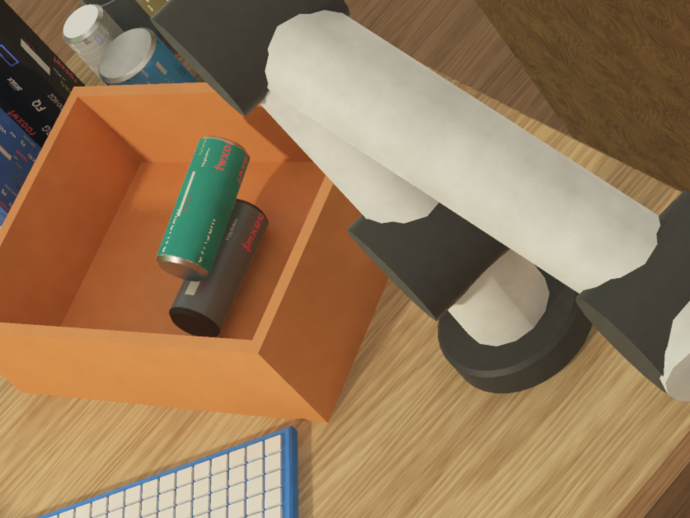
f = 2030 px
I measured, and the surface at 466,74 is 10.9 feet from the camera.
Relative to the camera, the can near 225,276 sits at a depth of 6.4 feet.
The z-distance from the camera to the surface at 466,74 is 10.9 feet.
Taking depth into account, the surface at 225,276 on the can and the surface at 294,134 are 1.2 feet apart.
